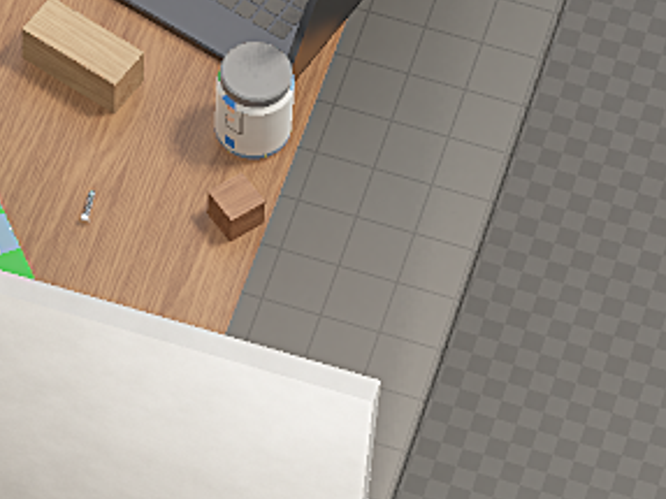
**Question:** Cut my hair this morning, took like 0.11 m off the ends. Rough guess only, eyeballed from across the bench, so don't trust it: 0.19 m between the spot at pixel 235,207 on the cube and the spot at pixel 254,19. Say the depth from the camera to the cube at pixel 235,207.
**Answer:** 4.3 m

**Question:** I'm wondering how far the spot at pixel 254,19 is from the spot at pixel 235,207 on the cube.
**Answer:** 0.22 m

